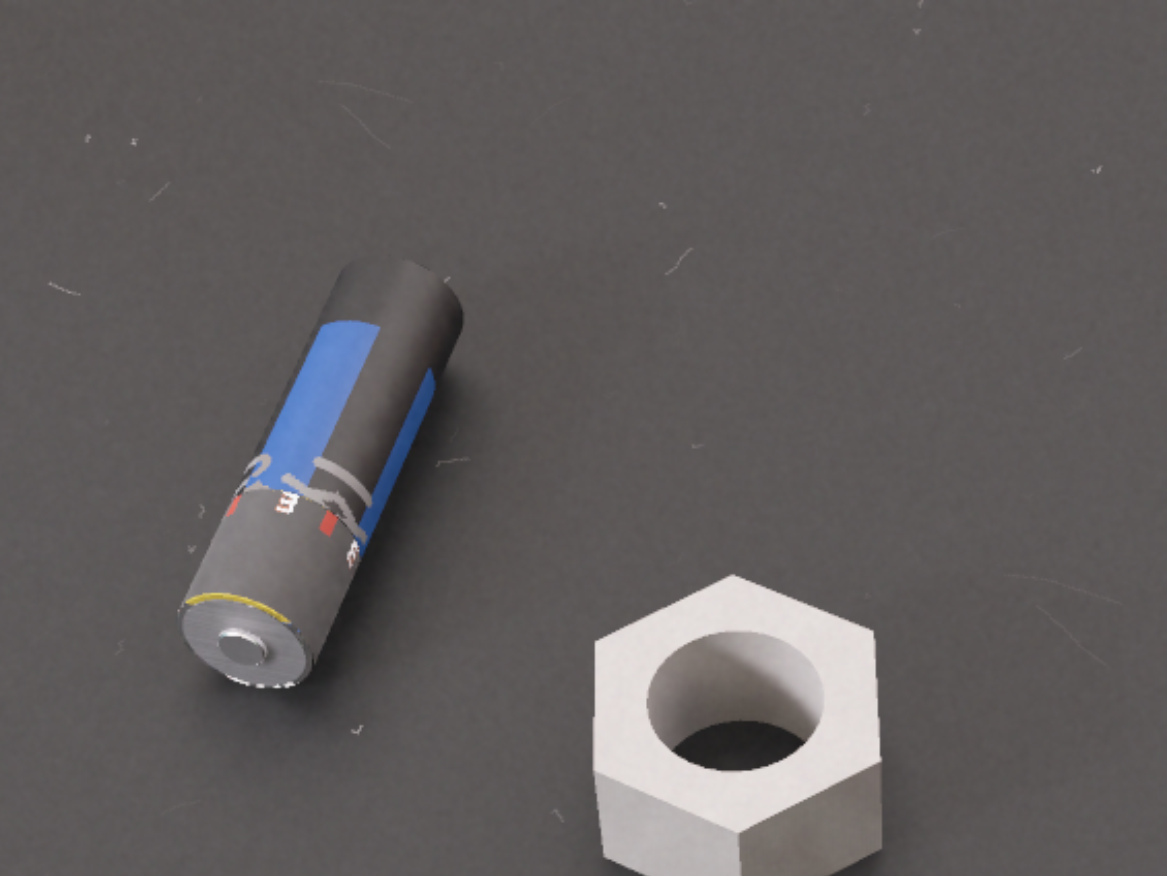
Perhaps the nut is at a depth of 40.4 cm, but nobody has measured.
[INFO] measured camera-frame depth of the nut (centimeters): 50.1
